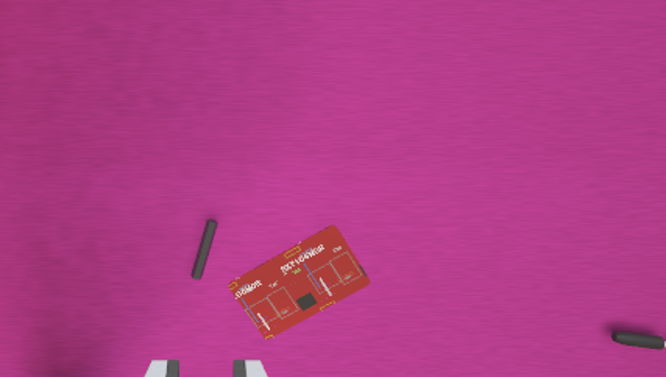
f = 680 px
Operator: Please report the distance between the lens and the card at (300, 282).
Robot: 0.48 m
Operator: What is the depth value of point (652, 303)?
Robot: 0.536 m
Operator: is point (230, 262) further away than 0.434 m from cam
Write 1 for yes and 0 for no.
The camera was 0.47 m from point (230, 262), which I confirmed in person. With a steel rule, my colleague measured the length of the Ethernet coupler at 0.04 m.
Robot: 1
